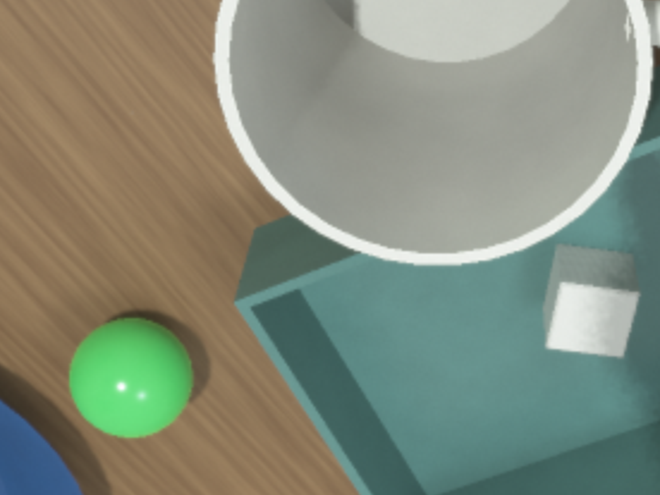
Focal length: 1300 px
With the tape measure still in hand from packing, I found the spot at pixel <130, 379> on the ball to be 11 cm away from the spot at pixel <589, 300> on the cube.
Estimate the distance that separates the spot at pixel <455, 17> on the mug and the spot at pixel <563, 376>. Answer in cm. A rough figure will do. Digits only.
10
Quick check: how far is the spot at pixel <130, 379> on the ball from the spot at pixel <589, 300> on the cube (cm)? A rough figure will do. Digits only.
11
